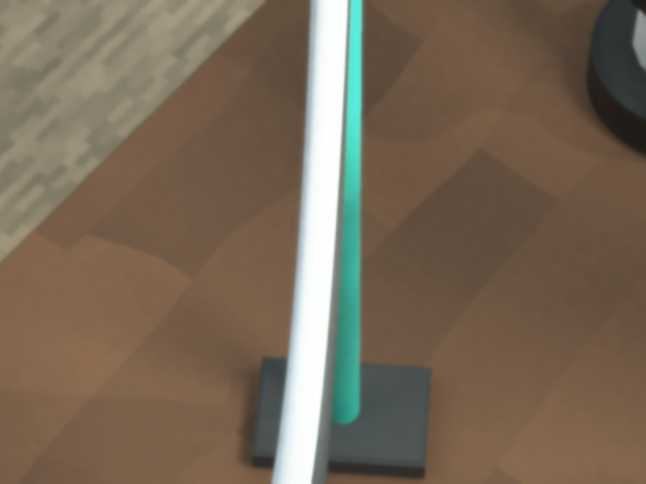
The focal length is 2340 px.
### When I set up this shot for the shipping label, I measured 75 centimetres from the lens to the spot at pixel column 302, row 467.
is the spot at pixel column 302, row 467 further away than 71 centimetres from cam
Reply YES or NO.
YES

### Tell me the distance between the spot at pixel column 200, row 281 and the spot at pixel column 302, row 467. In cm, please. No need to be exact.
44

